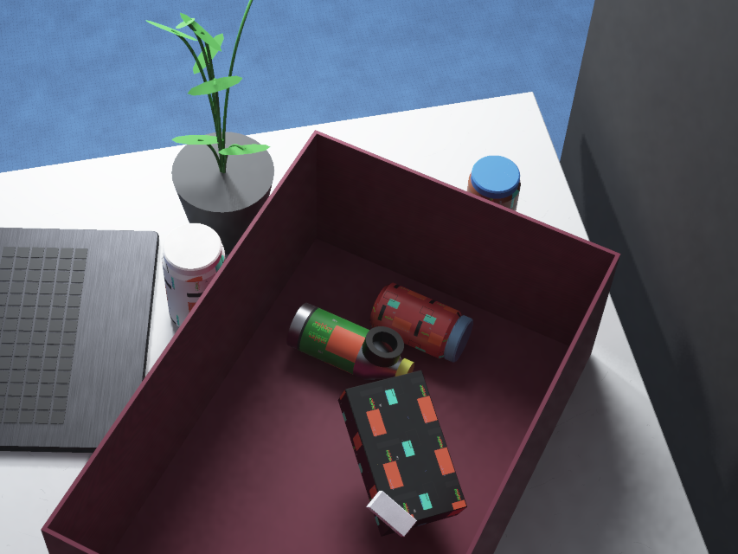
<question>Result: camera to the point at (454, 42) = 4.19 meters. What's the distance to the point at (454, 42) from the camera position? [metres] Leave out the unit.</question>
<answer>4.19</answer>
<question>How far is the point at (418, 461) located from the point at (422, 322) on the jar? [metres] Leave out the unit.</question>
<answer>0.3</answer>
